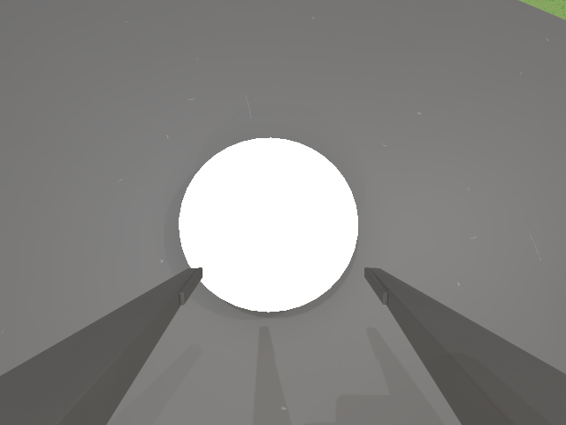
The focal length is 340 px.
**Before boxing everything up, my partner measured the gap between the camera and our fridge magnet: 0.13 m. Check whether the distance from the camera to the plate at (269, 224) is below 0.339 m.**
yes

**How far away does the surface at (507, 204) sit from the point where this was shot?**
About 0.3 m from the camera.

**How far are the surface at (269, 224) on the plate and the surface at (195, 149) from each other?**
My estimate is 0.096 m.

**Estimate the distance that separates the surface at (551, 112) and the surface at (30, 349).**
Just about 0.494 m.

